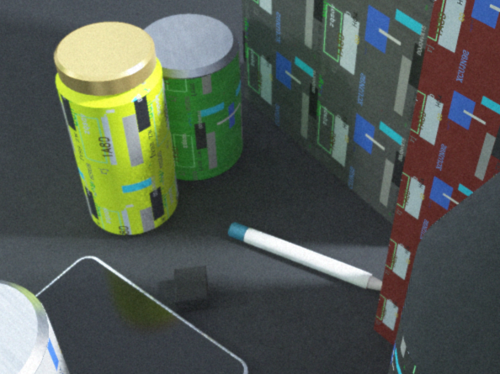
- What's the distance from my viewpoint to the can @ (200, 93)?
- 479mm
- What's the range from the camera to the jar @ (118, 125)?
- 423mm
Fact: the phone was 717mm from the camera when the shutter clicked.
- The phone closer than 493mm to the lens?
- no
